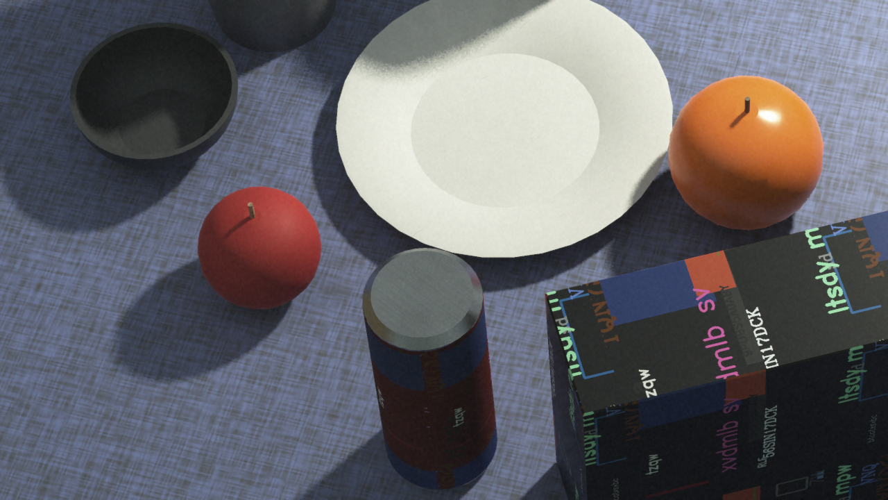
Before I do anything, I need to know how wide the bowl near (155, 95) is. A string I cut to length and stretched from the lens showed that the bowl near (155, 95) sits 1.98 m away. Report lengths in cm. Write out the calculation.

Distance ≈ 198.0 cm, as given
Edges: (69, 96), (236, 96)
Size in the image = 236 - 69 = 167 px
Focal length ≈ 2990 px
Physical size = distance · size in the image / focal length = 198.0 · 167 / 2990 = 11.1 cm
